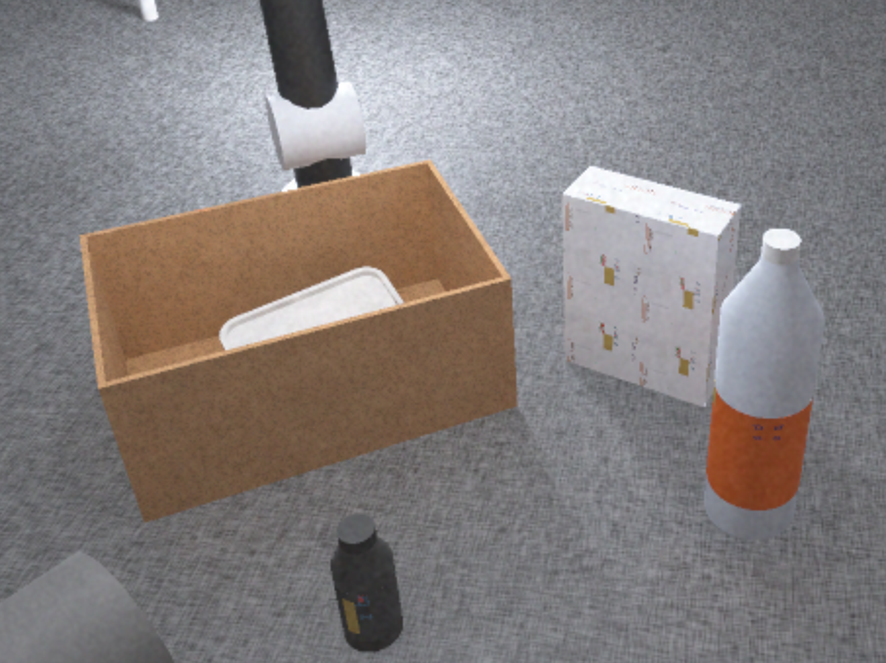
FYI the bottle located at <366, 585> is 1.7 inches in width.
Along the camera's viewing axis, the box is 38 inches out.
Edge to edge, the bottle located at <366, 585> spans 1.7 inches.
